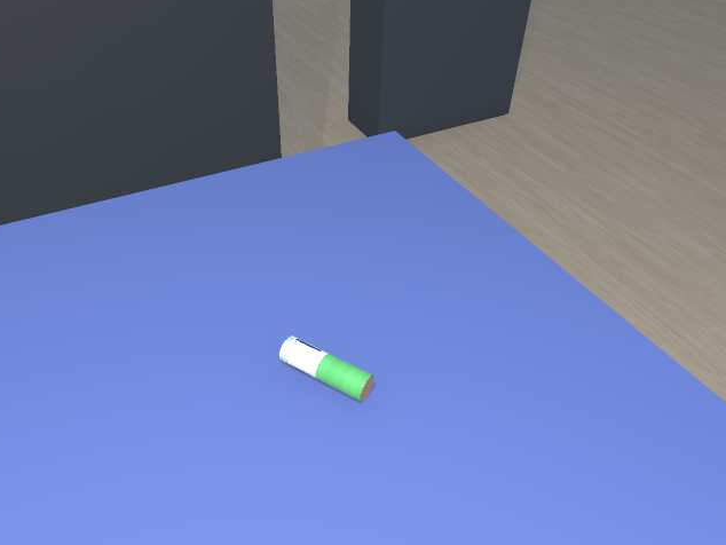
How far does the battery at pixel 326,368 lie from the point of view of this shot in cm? 31.2 cm
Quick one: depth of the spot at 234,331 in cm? 34.7 cm
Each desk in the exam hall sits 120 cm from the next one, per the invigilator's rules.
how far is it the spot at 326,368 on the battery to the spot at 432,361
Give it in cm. 6 cm
